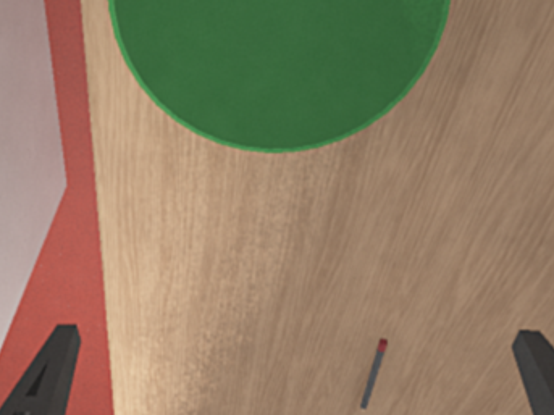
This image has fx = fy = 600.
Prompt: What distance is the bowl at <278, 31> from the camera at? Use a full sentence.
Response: The camera sees the bowl at <278, 31> at a depth of 0.344 m.

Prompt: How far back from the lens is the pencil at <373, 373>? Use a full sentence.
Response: Along the camera's viewing axis, the pencil at <373, 373> is 0.562 m out.

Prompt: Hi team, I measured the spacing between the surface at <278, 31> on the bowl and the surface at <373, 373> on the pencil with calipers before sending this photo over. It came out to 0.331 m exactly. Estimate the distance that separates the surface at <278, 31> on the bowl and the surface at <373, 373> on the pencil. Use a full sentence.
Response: The direct distance between the surface at <278, 31> on the bowl and the surface at <373, 373> on the pencil works out to 0.331 m.

